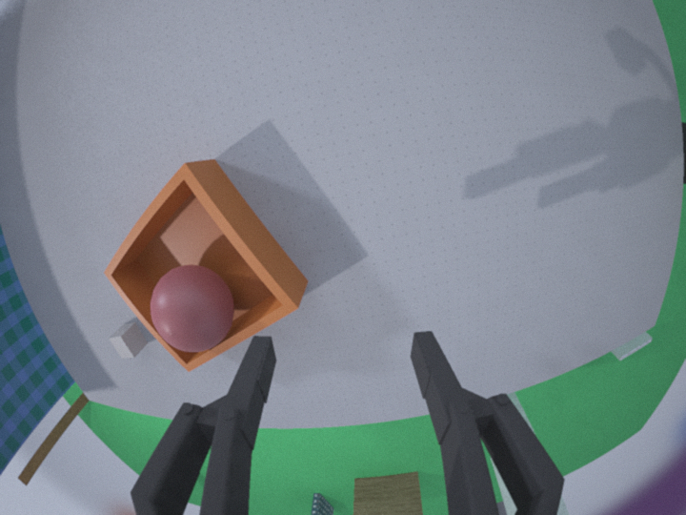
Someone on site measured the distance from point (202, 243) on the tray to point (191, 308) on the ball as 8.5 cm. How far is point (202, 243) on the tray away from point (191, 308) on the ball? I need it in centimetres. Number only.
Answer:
8.5
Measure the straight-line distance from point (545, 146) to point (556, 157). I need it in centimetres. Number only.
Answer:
2
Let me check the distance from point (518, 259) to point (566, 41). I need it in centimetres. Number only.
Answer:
26.1
